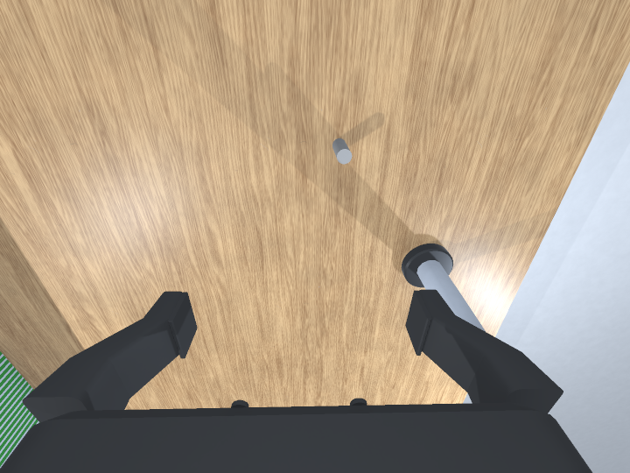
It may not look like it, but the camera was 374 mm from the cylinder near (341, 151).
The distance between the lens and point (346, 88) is 387 mm.
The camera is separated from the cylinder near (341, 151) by 374 mm.
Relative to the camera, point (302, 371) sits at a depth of 706 mm.
